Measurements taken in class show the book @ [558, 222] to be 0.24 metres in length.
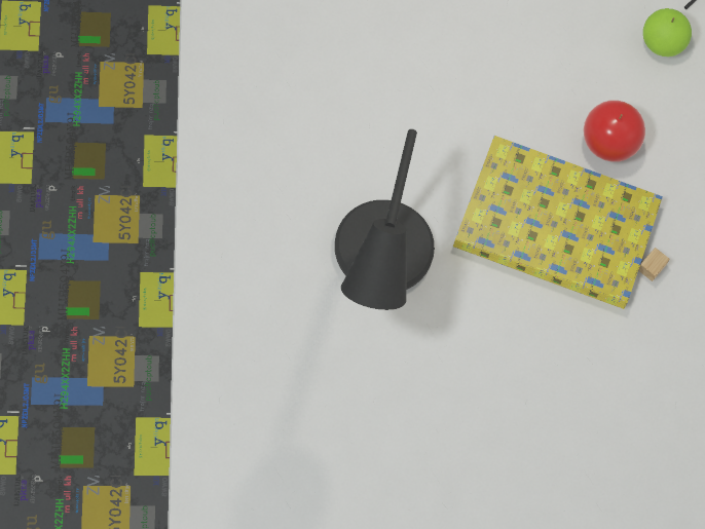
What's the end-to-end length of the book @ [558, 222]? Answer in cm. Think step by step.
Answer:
Actual size = 24.0 cm (your figure)
So the length is 24.0 cm.
